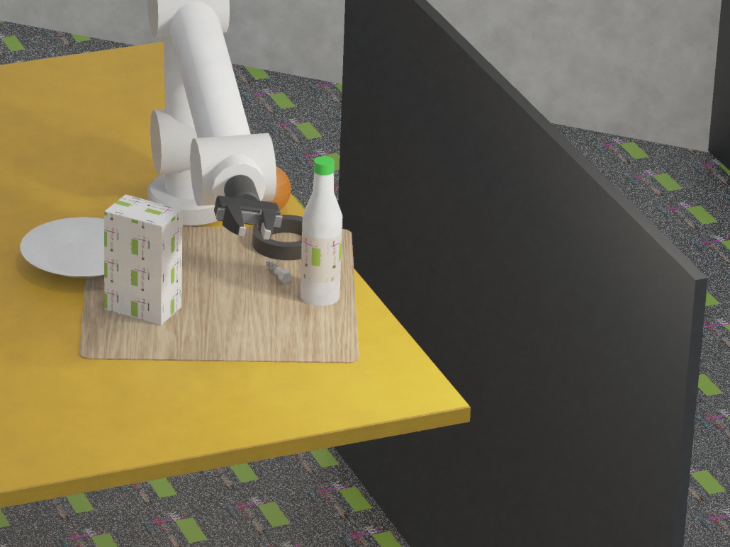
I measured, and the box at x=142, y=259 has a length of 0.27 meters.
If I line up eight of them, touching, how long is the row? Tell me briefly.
It works out to 2.16 meters.
